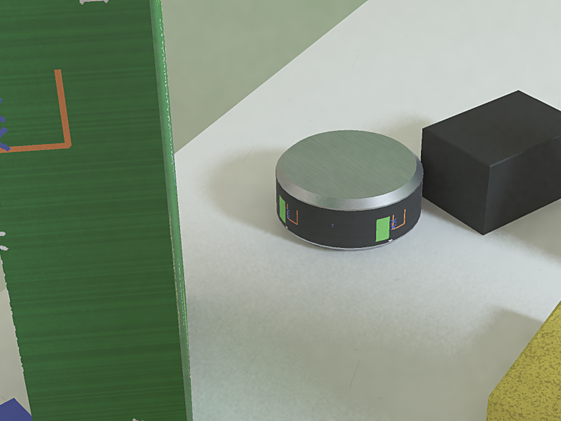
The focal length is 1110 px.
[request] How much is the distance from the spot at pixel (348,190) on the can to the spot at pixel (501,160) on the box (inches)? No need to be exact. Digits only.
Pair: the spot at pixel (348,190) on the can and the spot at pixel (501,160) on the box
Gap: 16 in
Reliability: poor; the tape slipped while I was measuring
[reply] 3
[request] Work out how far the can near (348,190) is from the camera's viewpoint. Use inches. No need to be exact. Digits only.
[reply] 24
